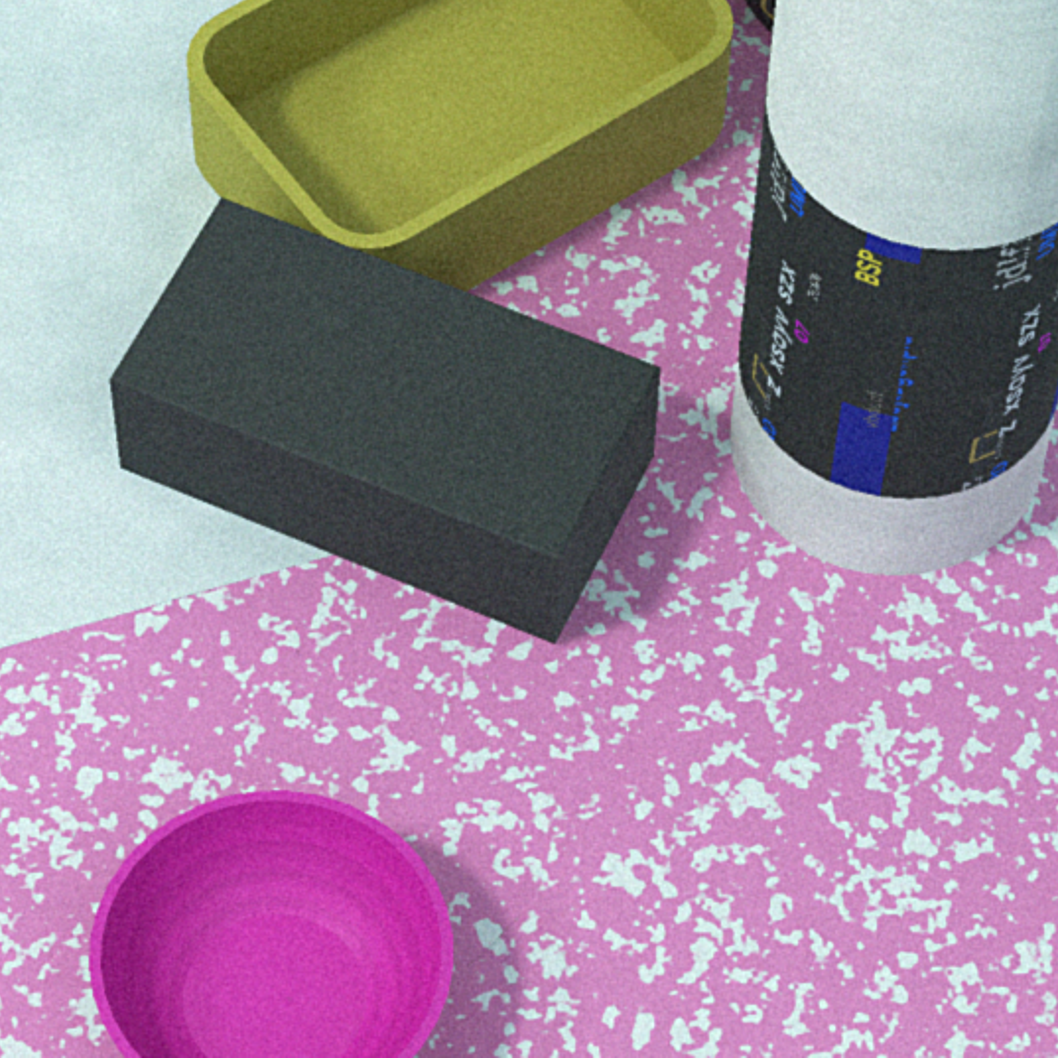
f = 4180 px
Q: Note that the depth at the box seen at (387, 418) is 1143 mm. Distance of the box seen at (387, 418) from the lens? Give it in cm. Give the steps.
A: Depth ≈ 114.3 cm (given)
There's nothing to calculate: the depth is 114.3 cm.
